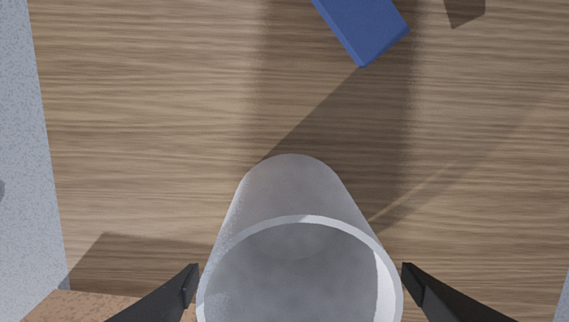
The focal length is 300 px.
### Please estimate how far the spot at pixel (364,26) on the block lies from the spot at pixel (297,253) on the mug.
15.2 cm.

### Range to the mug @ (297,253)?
21.6 cm.

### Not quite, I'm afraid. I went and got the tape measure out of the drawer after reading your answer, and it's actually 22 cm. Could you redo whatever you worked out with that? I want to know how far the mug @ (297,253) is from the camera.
22 cm.

